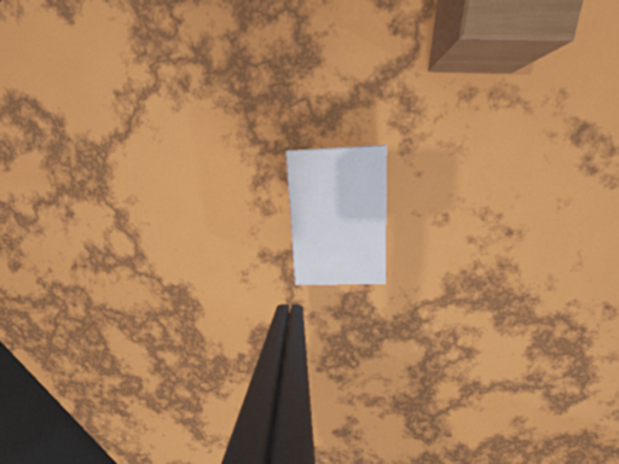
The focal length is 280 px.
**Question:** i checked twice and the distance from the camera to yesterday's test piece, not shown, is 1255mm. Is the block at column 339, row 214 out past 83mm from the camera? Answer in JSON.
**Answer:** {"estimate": true}

